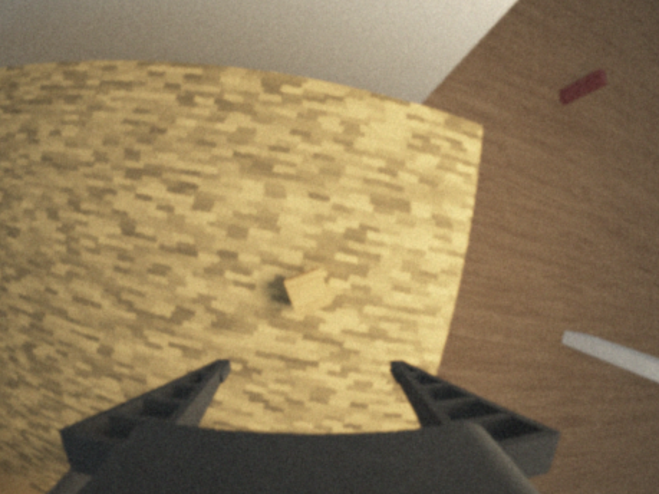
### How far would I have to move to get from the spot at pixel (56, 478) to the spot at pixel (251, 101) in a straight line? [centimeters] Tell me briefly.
About 81.3 cm.

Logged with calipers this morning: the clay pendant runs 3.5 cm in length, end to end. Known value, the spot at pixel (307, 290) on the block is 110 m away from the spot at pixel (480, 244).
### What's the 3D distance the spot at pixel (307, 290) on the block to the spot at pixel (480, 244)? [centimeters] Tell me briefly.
About 111.4 cm, going by the photo. Is 110 m a typo?

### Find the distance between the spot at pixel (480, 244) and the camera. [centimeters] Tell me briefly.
Around 134.1 cm.

